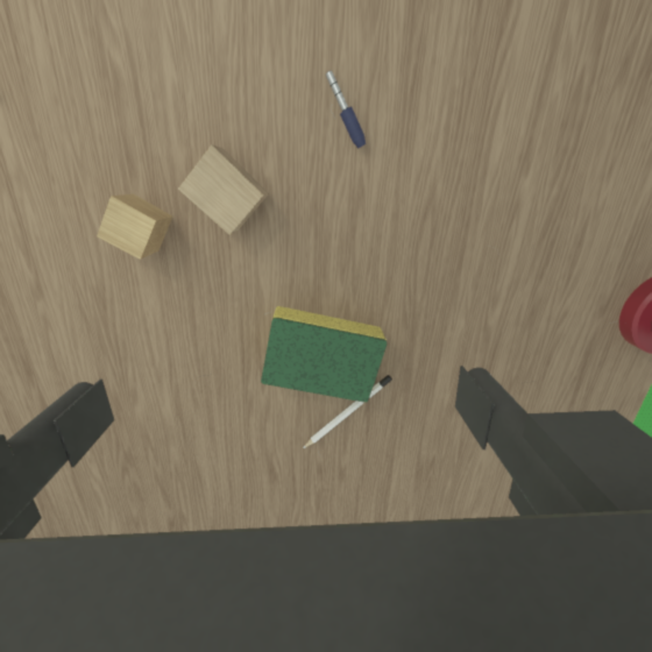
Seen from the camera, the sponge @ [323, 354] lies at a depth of 0.34m.
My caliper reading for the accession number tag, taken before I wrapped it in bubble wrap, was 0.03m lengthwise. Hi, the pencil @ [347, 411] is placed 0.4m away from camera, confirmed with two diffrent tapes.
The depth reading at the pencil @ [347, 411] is 0.4m.
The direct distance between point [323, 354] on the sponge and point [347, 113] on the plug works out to 0.21m.
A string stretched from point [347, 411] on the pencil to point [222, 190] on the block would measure 0.26m.
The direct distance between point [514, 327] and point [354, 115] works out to 0.26m.
